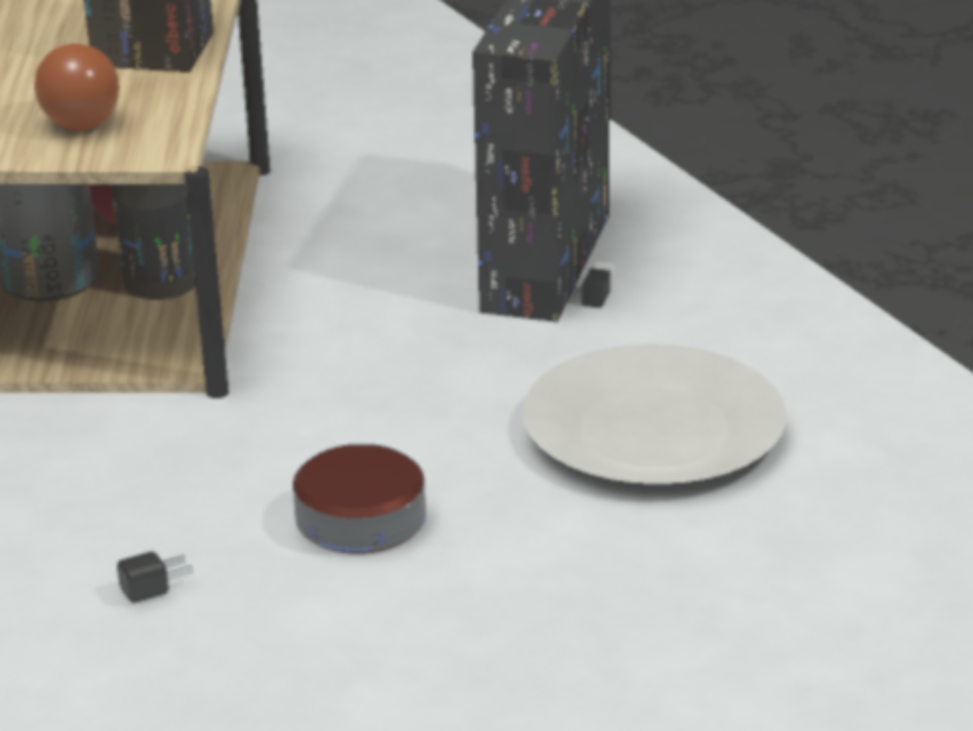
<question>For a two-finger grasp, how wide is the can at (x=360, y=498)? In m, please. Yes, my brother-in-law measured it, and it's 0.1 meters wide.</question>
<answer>0.1</answer>
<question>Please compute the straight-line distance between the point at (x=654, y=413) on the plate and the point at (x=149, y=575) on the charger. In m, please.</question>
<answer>0.46</answer>
